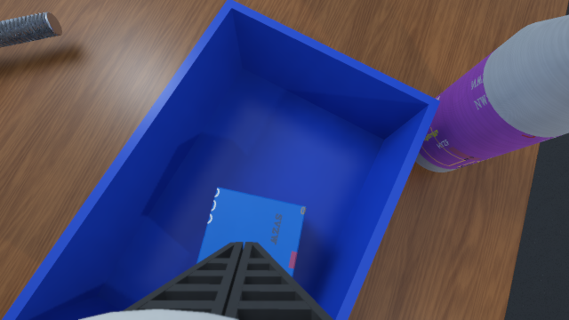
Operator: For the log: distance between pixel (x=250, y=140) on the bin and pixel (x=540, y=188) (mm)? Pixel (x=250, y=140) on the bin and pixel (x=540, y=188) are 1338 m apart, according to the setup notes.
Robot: That 1338 m doesn't fit this picture. I'd estimate 1338 mm.
